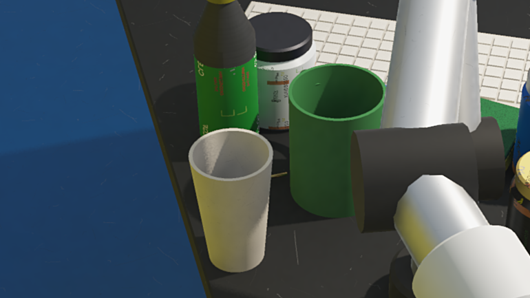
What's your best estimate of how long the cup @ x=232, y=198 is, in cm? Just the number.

12.2

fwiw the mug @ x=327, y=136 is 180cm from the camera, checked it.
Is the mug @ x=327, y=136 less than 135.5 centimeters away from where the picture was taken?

no

